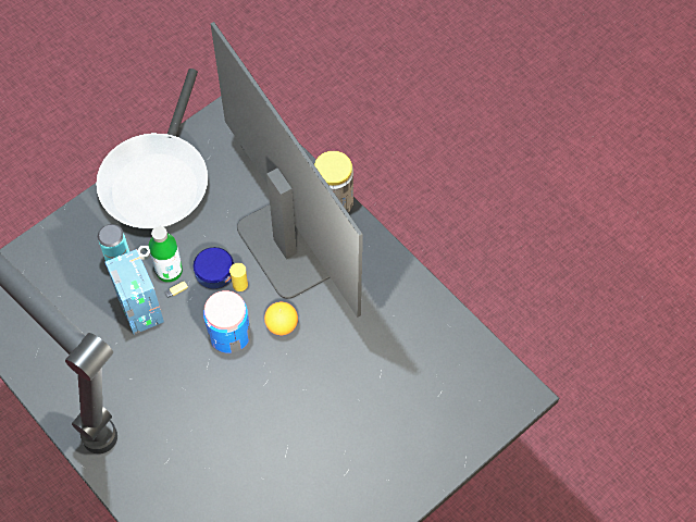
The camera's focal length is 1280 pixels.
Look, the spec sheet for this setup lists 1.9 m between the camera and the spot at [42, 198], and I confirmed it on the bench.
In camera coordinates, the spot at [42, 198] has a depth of 1.9 m.
